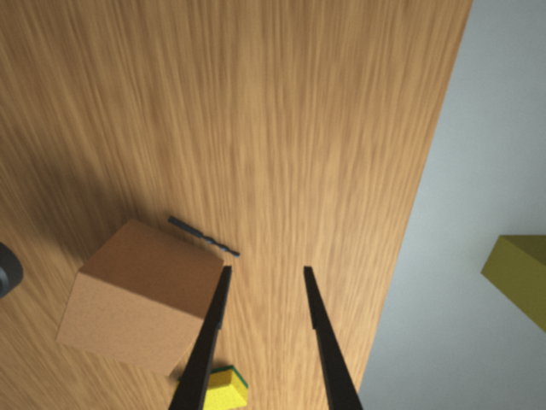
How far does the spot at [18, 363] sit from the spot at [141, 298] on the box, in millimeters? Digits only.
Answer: 351
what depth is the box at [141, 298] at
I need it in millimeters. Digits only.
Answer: 185
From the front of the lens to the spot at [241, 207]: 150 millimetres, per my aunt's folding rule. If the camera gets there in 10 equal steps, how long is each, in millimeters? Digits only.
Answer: 15
